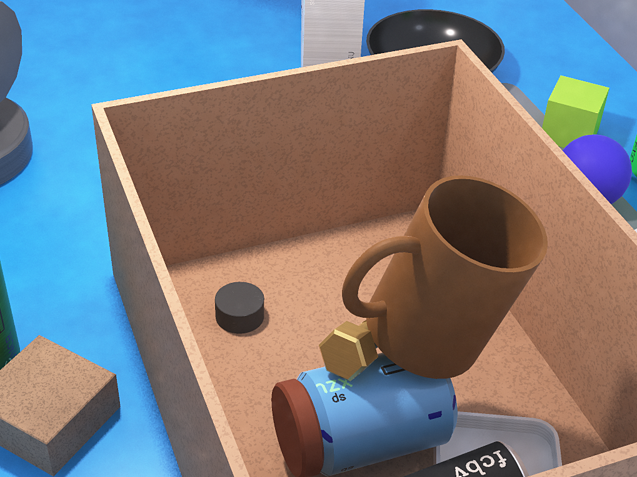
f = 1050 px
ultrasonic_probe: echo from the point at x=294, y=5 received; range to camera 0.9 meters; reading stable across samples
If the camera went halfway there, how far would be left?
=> 0.45 meters
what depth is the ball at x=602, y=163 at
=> 0.673 meters
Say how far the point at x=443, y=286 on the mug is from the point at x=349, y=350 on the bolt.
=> 0.06 meters
